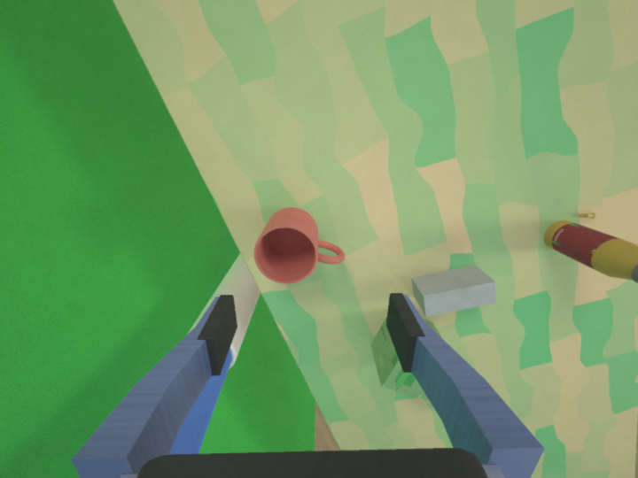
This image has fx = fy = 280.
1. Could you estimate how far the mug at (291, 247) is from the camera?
That's 40.5 centimetres.
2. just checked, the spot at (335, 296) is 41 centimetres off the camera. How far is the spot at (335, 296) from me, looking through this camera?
The answer is 41 centimetres.
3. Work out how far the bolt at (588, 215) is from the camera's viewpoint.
Depth: 36.2 centimetres.
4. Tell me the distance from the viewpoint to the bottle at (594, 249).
That's 31 centimetres.
